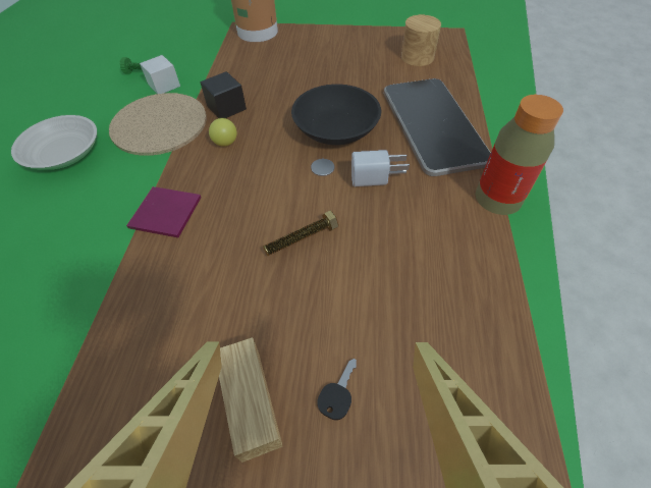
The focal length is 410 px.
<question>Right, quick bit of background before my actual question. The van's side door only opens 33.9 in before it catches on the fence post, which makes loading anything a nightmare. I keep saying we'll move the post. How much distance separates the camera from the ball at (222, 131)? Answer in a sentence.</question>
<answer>I'd estimate 15.9 in.</answer>
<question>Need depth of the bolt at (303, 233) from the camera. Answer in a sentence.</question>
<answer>The camera is 13.5 in from the bolt at (303, 233).</answer>
